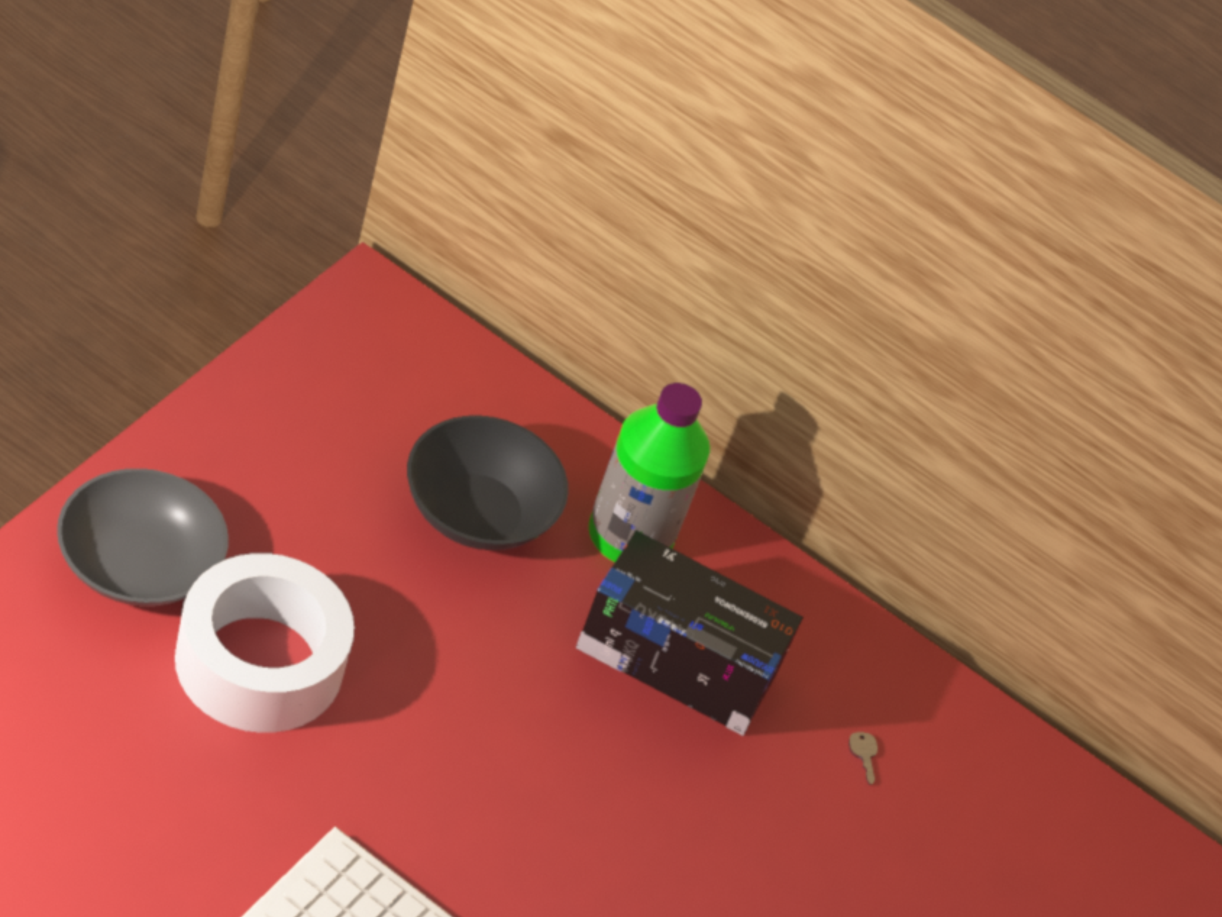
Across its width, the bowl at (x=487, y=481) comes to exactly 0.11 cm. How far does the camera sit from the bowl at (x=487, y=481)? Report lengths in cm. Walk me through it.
0.11 cm can't be right, so I'll go by the picture.
True size ≈ 11.4 cm
Endpoints: (409, 483), (566, 483)
Size in pixels = 566 - 409 = 157 px
Focal length ≈ 2830 px
Depth = focal length · true size / size in pixels = 2830 · 11.4 / 157 = 205.5 cm
